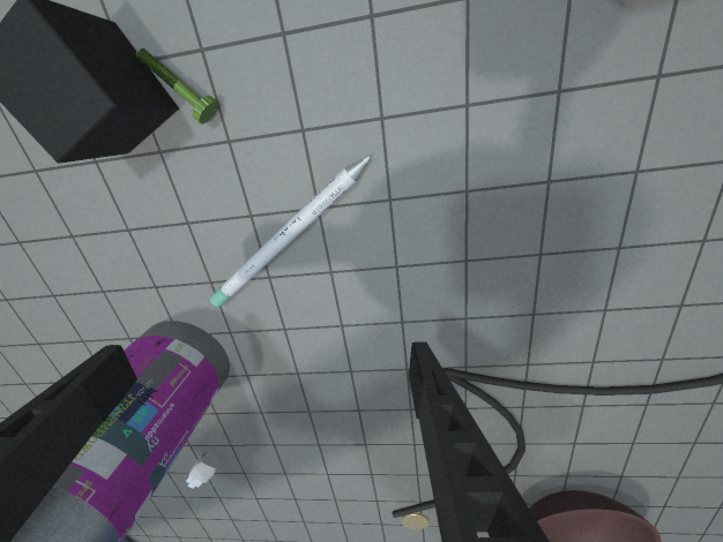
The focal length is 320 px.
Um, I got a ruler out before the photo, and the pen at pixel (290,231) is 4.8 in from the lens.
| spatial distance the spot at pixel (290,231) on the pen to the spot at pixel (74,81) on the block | 2.8 in. |
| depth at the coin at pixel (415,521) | 8.3 in. |
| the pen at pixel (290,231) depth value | 4.8 in. |
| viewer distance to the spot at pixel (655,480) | 6.8 in. |
